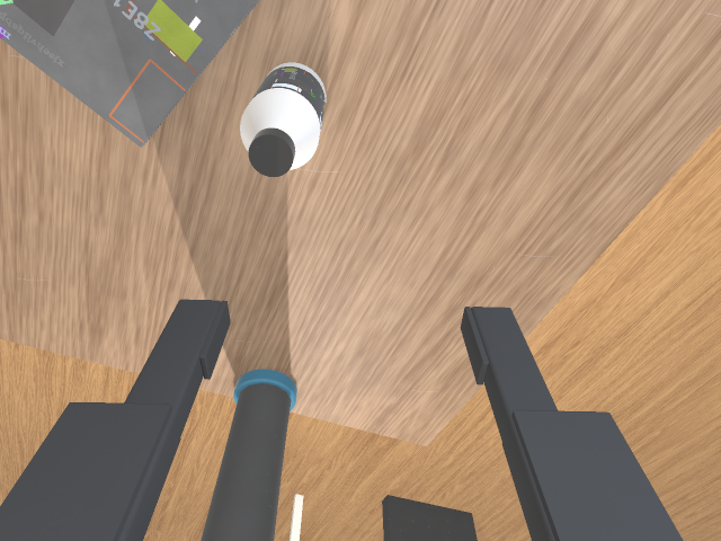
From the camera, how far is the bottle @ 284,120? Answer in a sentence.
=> The range from the camera to the bottle @ 284,120 is 31.1 centimetres.
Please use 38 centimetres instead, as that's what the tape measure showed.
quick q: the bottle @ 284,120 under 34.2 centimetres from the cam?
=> No.
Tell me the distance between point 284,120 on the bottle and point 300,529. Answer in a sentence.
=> The 3D distance between point 284,120 on the bottle and point 300,529 comes to 334.3 centimetres.
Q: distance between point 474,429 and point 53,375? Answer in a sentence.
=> A string stretched from point 474,429 to point 53,375 would measure 248.5 centimetres.
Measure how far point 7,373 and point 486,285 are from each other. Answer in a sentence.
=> The segment joining point 7,373 and point 486,285 has a length of 285.7 centimetres.
